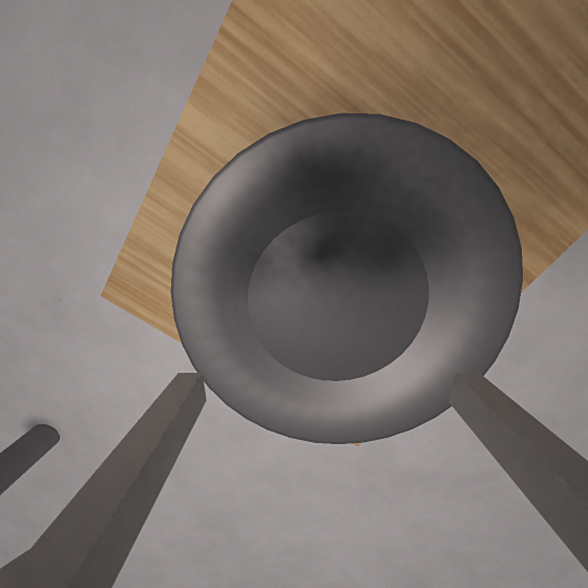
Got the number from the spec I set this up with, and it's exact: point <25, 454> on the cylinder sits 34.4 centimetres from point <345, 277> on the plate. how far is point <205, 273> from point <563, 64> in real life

~26.4 centimetres.

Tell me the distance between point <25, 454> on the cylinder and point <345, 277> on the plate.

34.4 centimetres.

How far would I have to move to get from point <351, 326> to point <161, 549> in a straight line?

~40 centimetres.

